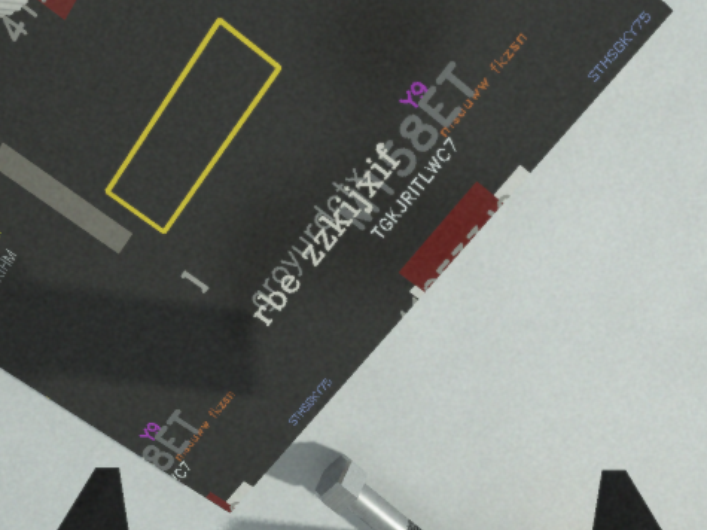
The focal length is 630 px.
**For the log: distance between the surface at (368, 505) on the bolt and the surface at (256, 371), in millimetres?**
46

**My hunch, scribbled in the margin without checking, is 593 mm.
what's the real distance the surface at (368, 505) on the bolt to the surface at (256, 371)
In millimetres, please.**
46

